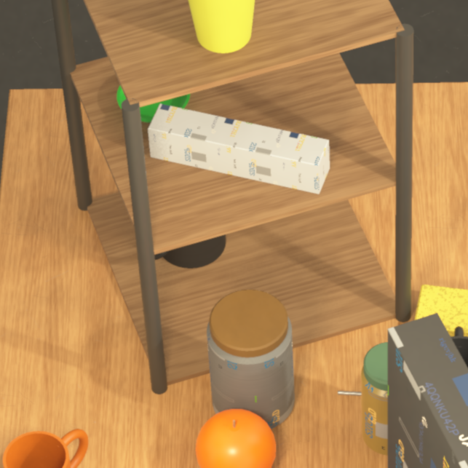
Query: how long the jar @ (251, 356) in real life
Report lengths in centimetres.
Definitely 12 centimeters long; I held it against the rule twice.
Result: 12 centimeters
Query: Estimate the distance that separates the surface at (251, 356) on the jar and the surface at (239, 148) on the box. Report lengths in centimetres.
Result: About 20 centimeters
